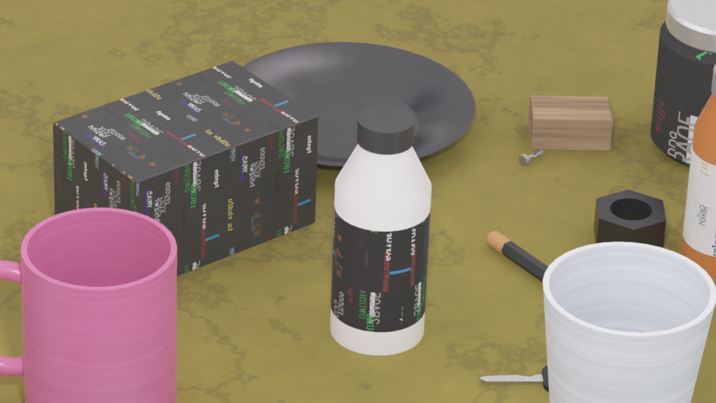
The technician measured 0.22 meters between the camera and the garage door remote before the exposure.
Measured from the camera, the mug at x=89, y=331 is 1.53 meters away.
